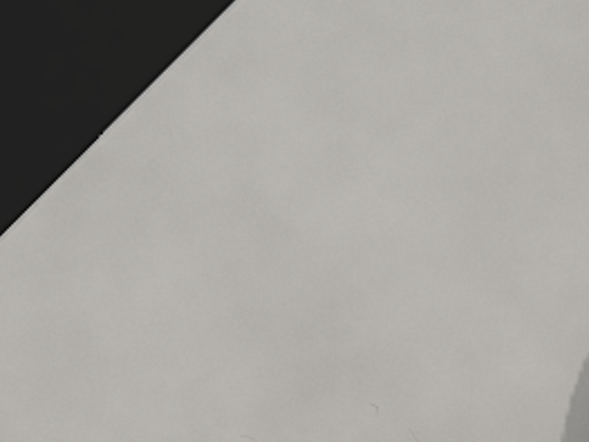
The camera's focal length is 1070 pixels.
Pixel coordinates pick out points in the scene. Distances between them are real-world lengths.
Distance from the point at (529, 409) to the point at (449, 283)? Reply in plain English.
I get 5 cm.
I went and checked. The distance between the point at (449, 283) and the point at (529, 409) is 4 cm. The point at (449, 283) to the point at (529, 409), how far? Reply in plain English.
That's given as 4 cm.
